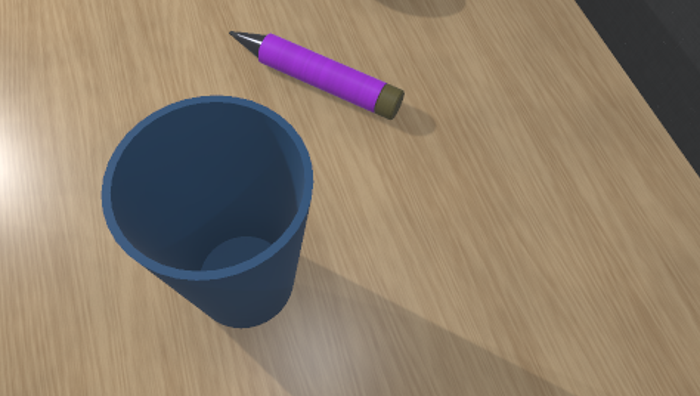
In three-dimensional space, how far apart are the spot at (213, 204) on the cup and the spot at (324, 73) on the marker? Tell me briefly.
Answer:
The distance is about 4.4 inches.
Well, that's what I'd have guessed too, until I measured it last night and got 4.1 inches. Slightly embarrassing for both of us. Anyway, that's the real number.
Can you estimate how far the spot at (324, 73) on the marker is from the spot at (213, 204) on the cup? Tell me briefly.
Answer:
I get 4.1 inches.
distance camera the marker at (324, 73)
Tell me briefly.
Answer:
12 inches.
